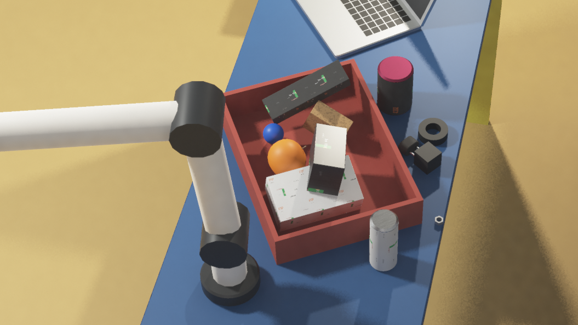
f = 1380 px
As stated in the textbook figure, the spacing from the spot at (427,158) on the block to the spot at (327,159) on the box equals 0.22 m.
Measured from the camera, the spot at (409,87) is 2.61 m away.
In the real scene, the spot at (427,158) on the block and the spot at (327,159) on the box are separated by 0.22 m, point to point.
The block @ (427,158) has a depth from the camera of 2.54 m.
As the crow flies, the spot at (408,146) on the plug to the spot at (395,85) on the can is 0.12 m.
